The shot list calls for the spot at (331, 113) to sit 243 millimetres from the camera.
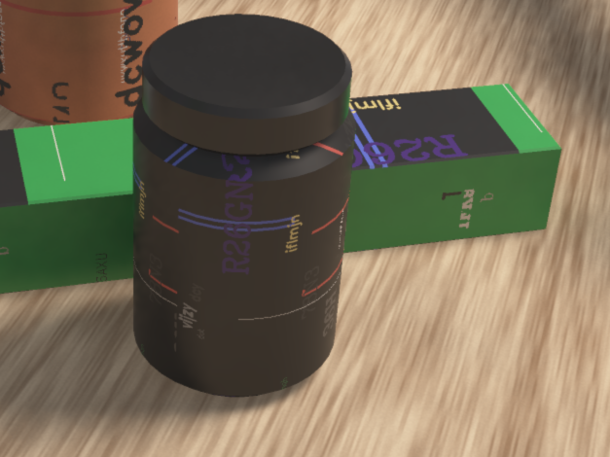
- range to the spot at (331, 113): 367 millimetres
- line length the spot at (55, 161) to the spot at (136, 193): 70 millimetres
